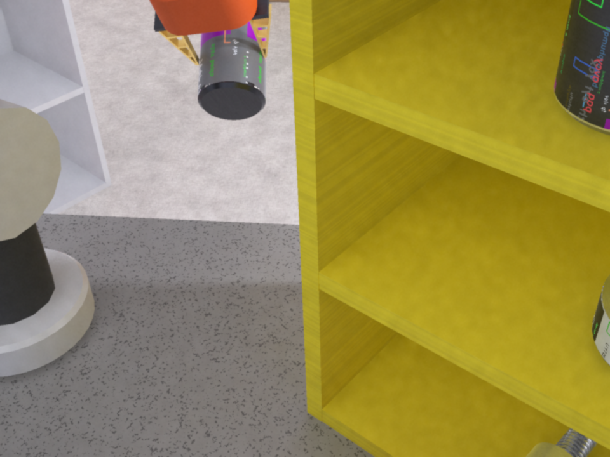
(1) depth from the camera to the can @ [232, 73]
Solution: About 31 inches from the camera.
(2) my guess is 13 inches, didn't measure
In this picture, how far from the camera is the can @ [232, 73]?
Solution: I'd say 31 inches.
